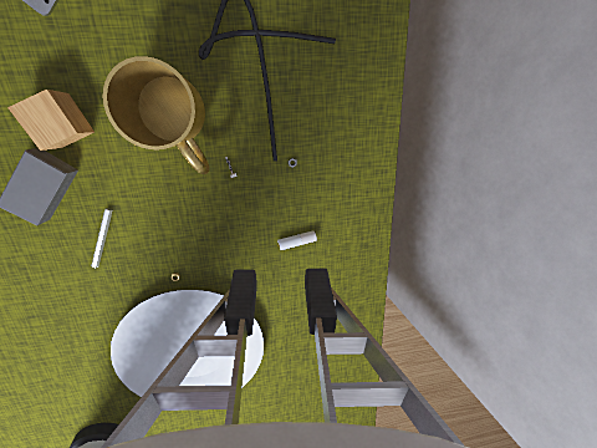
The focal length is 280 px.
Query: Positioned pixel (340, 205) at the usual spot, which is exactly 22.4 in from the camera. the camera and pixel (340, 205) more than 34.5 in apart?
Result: no
